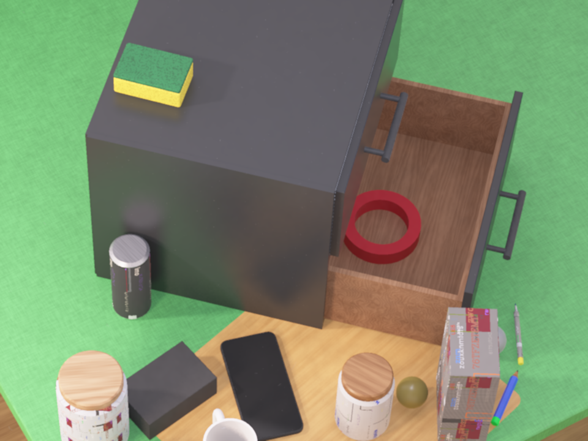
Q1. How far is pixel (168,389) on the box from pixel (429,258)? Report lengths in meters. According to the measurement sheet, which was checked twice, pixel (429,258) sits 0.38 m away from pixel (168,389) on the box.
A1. 0.38

